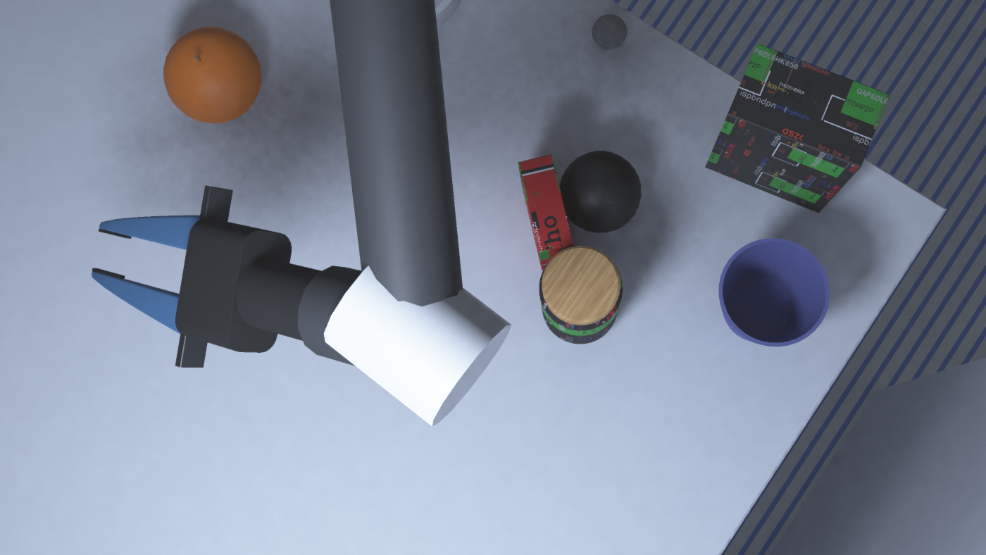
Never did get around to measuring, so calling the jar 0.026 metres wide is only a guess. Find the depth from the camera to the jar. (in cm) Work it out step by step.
Real span ≈ 5.9 cm
Edge pixels: (539, 295), (621, 295)
Apparent span = 621 − 539 = 82 px
Focal length ≈ 1220 px
Distance = focal length × real span ÷ apparent span = 1220 × 5.9 ÷ 82 = 87.8 cm
